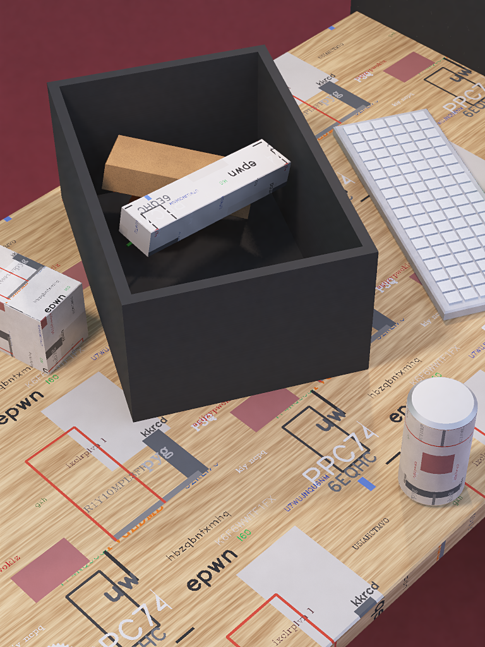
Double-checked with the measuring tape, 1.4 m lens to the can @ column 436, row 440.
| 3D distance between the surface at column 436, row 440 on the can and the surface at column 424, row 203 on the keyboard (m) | 0.5 |
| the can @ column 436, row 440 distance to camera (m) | 1.4 |
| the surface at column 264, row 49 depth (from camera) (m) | 1.8 |
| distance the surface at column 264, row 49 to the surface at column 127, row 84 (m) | 0.2 |
